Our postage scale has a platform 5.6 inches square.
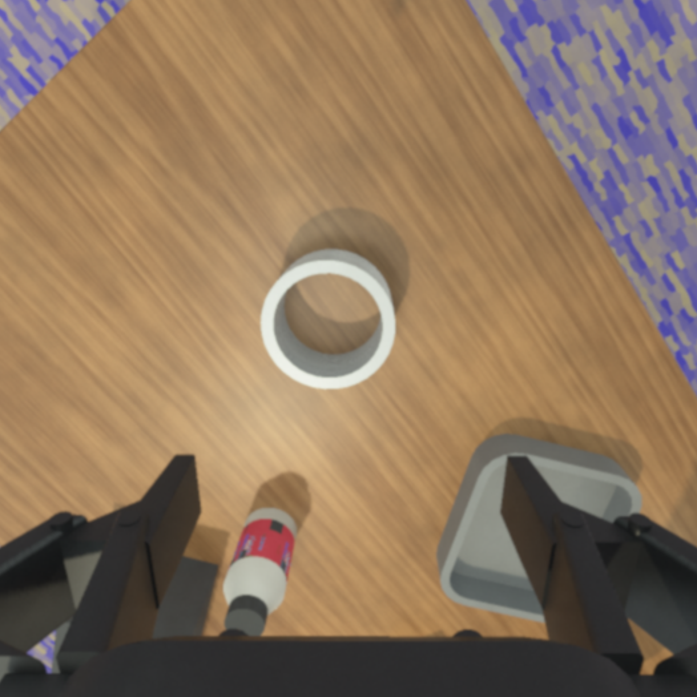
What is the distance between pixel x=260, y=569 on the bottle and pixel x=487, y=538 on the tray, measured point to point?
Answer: 8.1 inches
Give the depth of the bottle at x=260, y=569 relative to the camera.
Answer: 15.4 inches
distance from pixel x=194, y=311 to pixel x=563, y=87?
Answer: 42.8 inches
